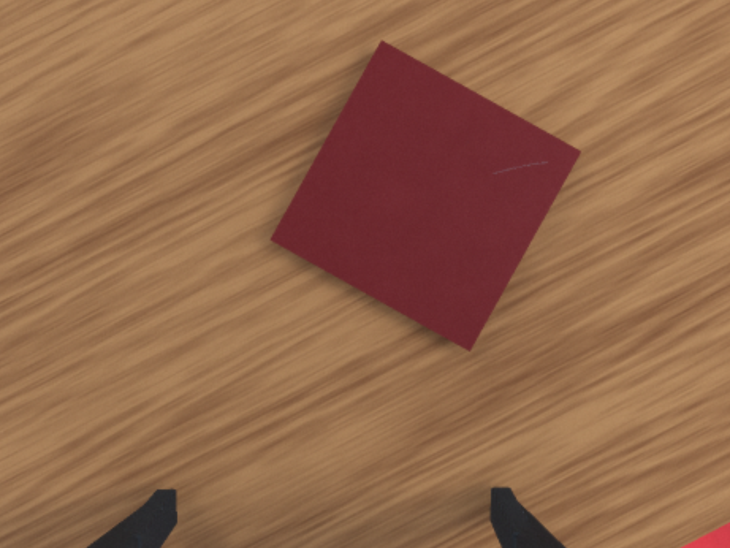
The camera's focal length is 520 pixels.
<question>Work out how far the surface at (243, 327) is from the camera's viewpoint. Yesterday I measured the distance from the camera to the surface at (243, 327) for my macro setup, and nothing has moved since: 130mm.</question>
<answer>130mm</answer>
